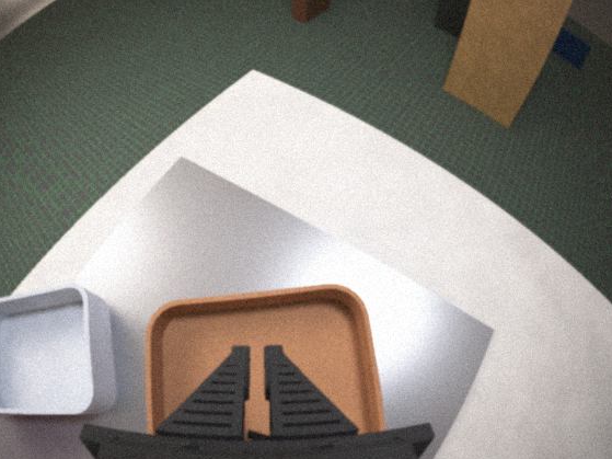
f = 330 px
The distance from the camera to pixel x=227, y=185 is 28.7 cm.
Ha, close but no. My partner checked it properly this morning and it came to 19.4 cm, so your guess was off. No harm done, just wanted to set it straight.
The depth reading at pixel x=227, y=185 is 19.4 cm.
